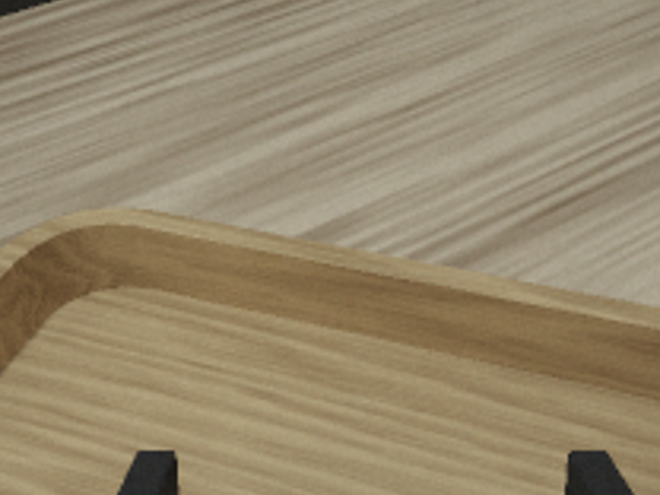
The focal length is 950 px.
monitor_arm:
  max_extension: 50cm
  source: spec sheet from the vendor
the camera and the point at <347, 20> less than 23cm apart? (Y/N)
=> N
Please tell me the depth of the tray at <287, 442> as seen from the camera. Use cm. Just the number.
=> 19
